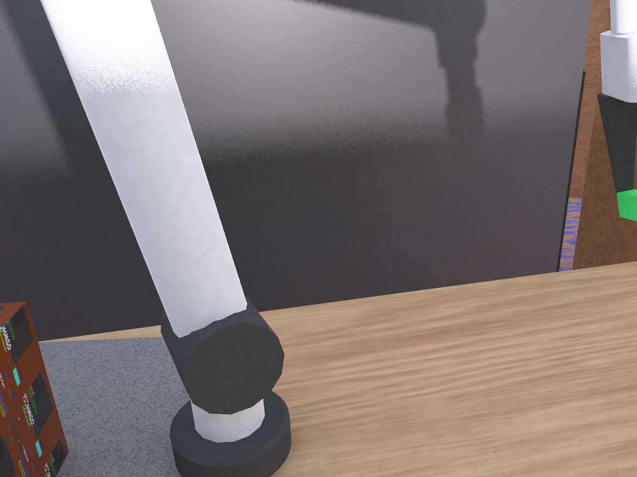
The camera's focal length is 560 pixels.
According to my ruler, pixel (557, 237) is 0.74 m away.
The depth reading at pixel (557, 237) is 0.74 m.
